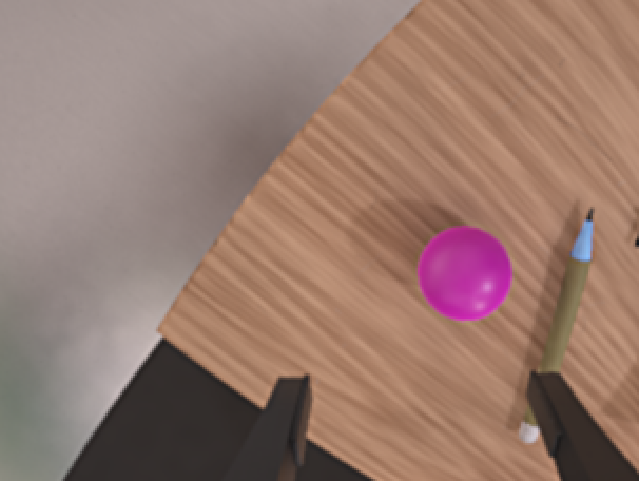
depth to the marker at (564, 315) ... 20.9 centimeters.
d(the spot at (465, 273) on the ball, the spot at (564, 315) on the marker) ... 7.3 centimeters.
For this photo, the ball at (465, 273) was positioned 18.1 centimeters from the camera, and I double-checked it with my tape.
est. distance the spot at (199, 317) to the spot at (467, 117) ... 17.9 centimeters.
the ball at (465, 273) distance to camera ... 18.1 centimeters.
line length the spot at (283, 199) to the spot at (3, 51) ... 145.5 centimeters.
